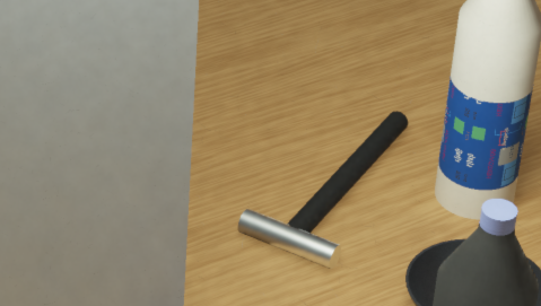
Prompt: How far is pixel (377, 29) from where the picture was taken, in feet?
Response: 8

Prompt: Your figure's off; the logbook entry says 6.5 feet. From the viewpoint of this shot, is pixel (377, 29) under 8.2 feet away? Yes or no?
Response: Yes.

